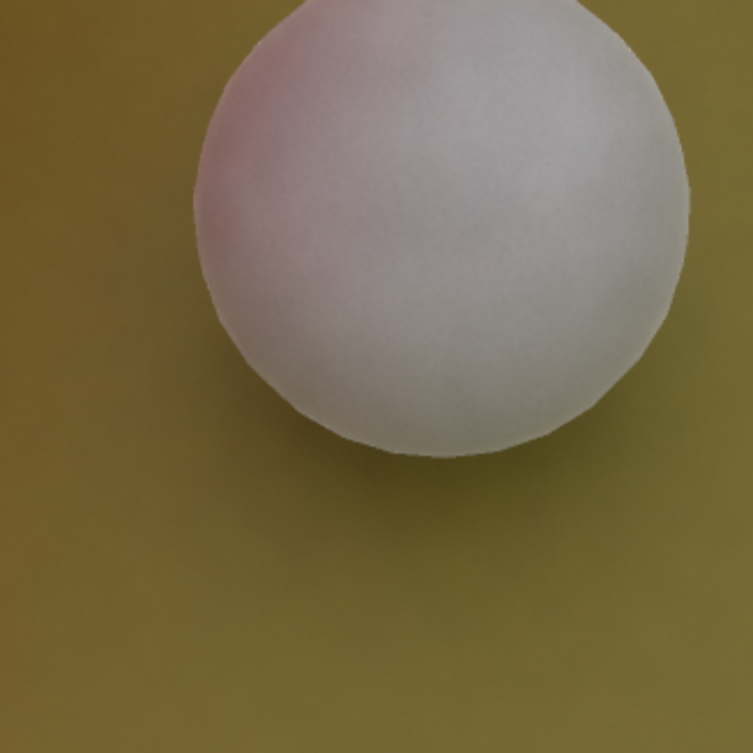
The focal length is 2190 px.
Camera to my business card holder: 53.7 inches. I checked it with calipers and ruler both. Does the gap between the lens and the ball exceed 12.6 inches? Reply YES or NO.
NO.
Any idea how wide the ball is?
Approximately 2.6 inches.
